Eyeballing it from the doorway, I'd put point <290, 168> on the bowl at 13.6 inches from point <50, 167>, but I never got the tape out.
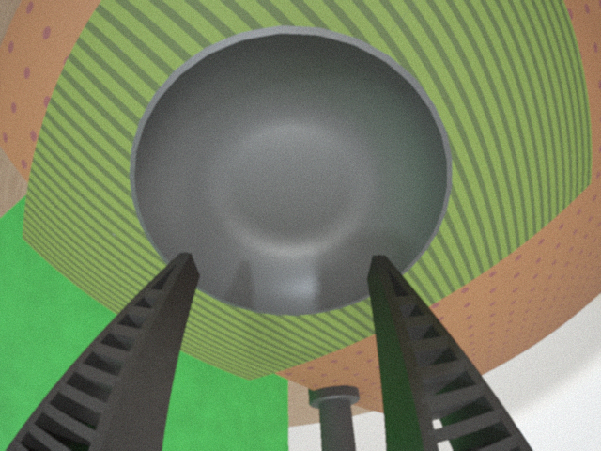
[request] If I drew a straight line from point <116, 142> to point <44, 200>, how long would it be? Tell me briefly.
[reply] Going straight from point <116, 142> to point <44, 200> covers 4.5 inches.
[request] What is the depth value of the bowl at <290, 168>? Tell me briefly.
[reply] The camera depth at the bowl at <290, 168> is 5.6 inches.
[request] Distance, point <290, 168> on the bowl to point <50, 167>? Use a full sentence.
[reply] In the real scene, point <290, 168> on the bowl and point <50, 167> are separated by 7.5 inches, point to point.
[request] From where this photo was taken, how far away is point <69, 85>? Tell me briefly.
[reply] Point <69, 85> has a depth from the camera of 3.9 inches.
